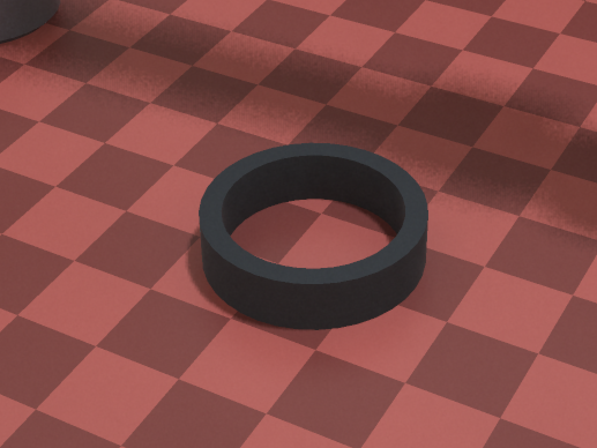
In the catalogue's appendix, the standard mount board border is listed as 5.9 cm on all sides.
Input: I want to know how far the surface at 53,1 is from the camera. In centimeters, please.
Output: Roughly 74 cm from the viewpoint.
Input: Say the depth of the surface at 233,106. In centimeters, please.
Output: 67.8 cm, roughly.
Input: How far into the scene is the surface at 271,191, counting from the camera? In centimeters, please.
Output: It's roughly 61.1 cm from the lens.
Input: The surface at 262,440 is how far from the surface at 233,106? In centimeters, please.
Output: That's roughly 21.9 cm.
